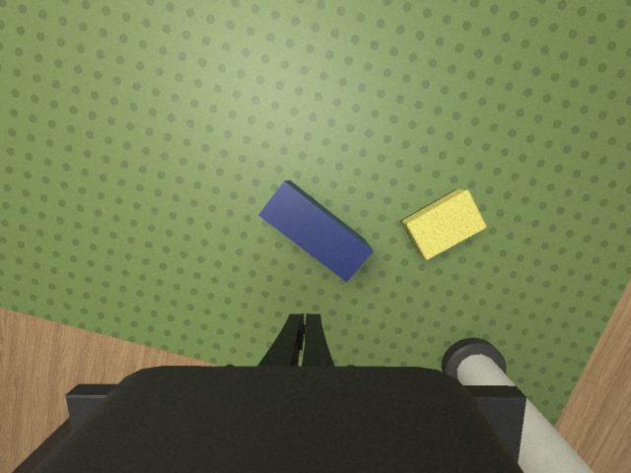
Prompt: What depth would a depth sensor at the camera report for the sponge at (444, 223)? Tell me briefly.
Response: 40.4 centimeters, roughly.

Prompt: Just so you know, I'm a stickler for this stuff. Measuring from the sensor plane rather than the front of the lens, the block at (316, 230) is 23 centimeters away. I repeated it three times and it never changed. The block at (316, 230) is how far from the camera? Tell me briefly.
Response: It's 23 centimeters away.

